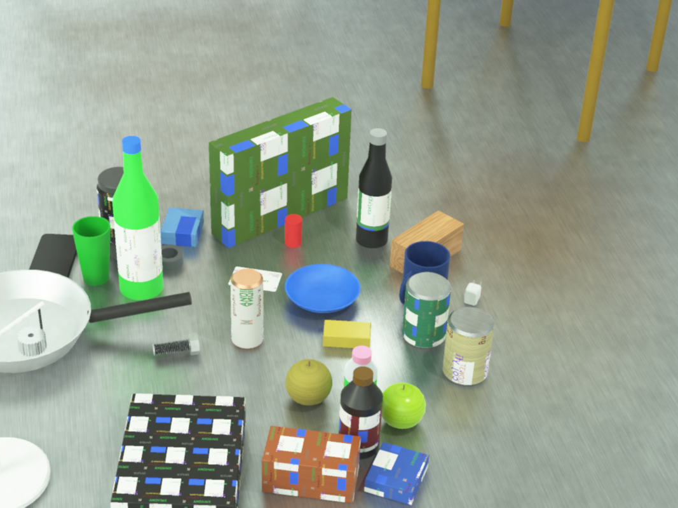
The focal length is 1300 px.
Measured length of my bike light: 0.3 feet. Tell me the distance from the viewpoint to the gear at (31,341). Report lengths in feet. 6 feet.
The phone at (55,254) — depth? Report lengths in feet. 7.6 feet.
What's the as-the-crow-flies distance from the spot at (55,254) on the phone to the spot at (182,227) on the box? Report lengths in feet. 0.8 feet.
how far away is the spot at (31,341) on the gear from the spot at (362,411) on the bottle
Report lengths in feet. 1.6 feet.
